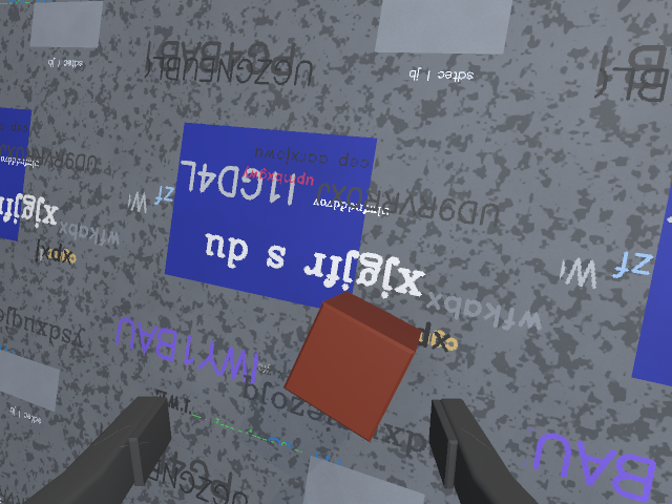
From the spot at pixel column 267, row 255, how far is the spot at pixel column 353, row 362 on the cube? Approx. 7.6 centimeters.
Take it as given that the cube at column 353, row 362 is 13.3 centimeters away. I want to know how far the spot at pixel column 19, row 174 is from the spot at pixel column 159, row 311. Approx. 13.2 centimeters.
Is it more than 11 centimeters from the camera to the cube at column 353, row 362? Yes.
